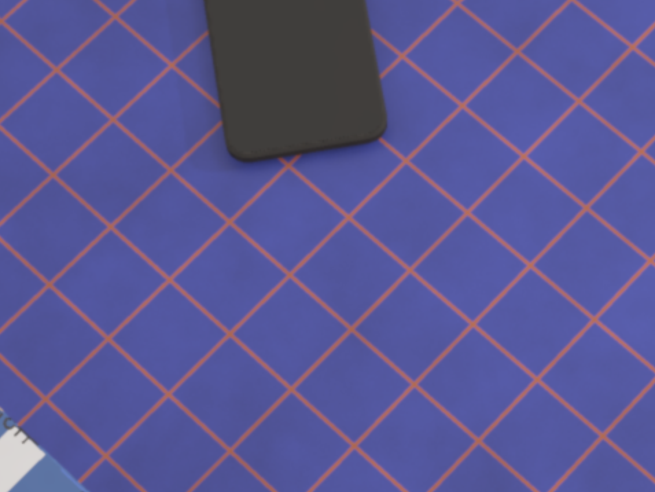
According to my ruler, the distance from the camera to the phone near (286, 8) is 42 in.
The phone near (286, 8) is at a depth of 42 in.
